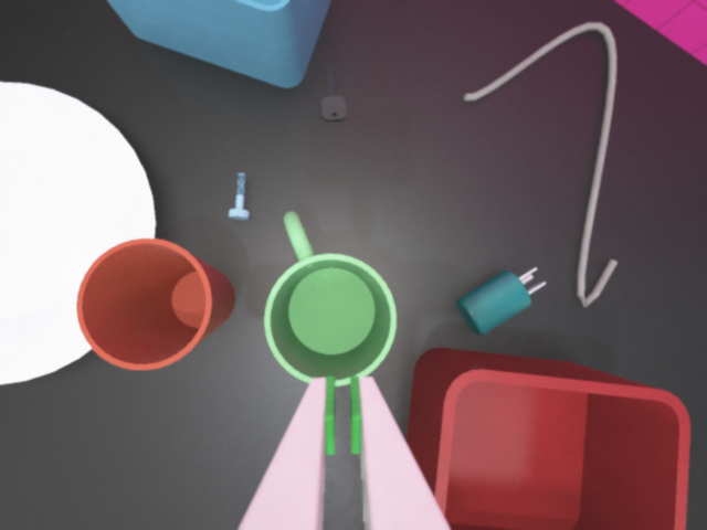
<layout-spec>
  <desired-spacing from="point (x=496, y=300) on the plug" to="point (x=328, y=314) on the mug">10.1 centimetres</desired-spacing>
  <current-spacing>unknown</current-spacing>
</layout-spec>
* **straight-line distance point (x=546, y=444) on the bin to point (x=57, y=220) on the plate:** 41.5 centimetres
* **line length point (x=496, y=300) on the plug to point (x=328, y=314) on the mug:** 12.6 centimetres
